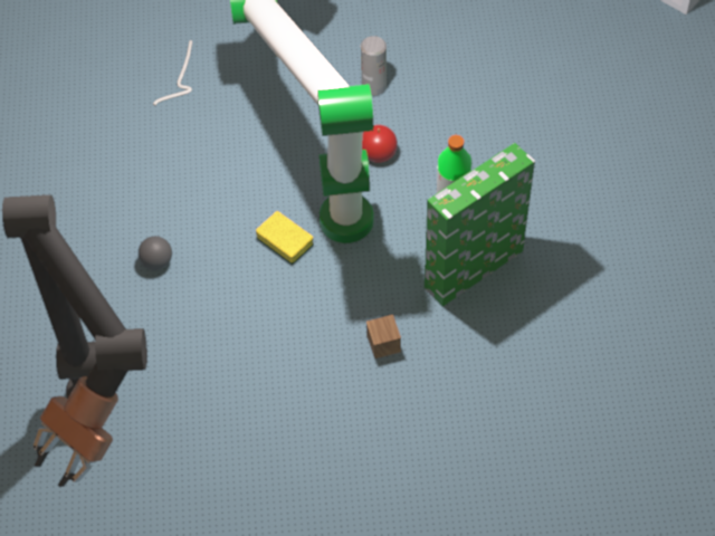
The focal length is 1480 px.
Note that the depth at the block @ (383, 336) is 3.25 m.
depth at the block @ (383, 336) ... 3.25 m.
